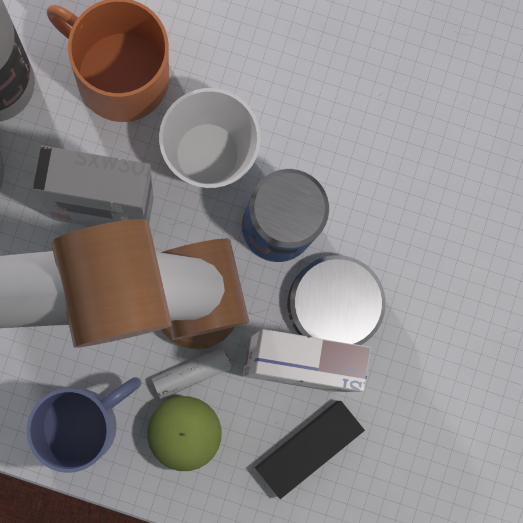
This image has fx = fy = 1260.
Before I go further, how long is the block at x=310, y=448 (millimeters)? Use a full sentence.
The longest visible dimension of the block at x=310, y=448 is 96 mm.

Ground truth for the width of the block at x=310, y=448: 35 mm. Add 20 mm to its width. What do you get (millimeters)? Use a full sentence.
That comes to 55 mm.

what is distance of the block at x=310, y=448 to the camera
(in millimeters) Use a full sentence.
The distance from the camera to the block at x=310, y=448 is 1097 mm.

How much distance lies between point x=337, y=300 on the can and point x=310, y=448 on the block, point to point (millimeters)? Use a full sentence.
As the crow flies, point x=337, y=300 on the can to point x=310, y=448 on the block is 131 mm.

